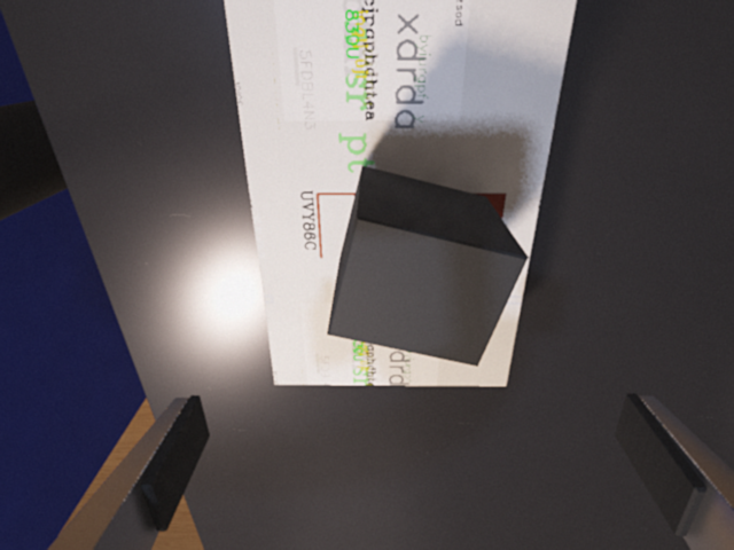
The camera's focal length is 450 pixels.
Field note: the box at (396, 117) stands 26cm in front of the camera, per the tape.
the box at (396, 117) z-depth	26cm
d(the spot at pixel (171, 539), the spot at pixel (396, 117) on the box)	249.5cm
